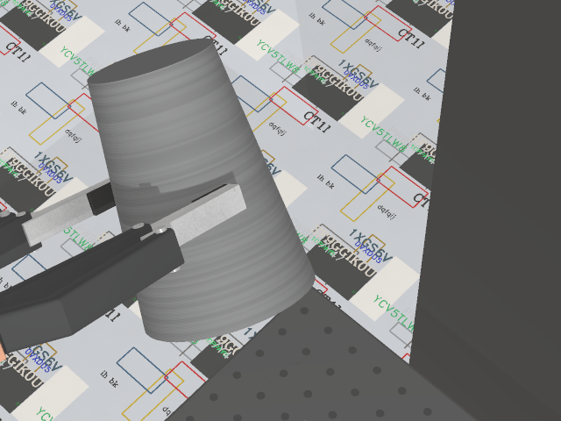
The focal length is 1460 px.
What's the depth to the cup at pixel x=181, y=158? approximately 591 millimeters
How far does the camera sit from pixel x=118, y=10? approximately 2199 millimeters
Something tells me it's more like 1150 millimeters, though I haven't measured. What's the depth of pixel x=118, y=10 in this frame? approximately 2199 millimeters
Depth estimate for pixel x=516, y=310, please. approximately 1005 millimeters
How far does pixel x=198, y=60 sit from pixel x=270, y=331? approximately 301 millimeters
